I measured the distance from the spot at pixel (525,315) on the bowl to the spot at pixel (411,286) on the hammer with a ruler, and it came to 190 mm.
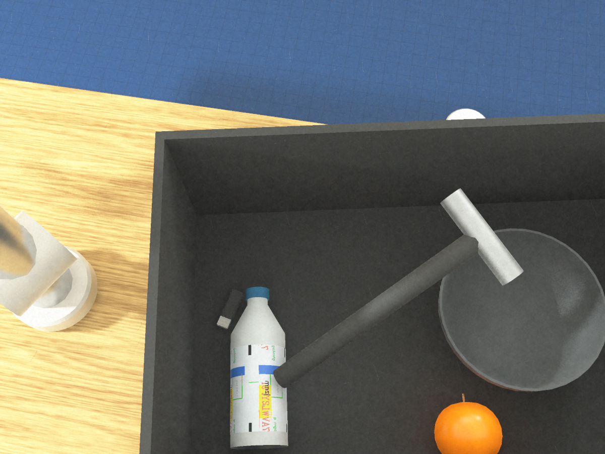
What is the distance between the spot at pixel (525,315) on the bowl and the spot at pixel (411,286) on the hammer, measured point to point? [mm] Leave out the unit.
190
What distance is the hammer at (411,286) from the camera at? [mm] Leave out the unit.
604
